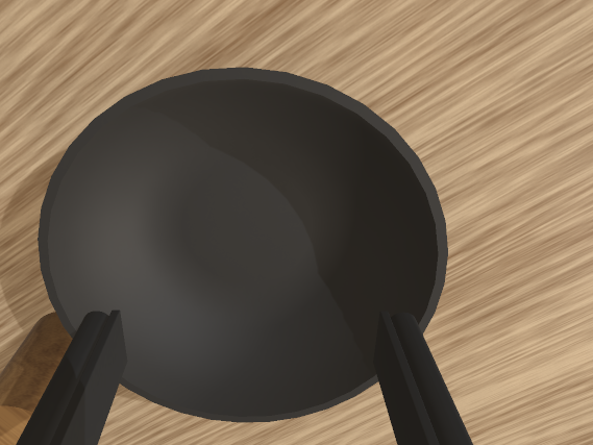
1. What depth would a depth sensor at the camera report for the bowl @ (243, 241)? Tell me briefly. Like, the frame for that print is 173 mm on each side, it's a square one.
Roughly 186 mm.
